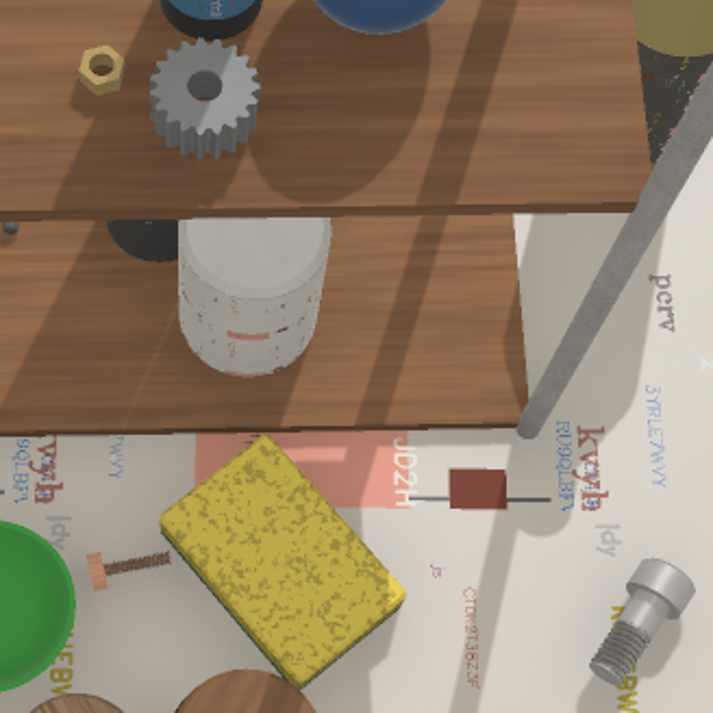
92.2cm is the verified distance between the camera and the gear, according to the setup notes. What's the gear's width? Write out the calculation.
Depth ≈ 92.2 cm (given)
Edges: (151, 97), (257, 97)
Span in pixels = 257 - 151 = 106 px
Focal length ≈ 1720 px
Actual span = depth × span in pixels / focal length = 92.2 × 106 / 1720 = 5.7 cm
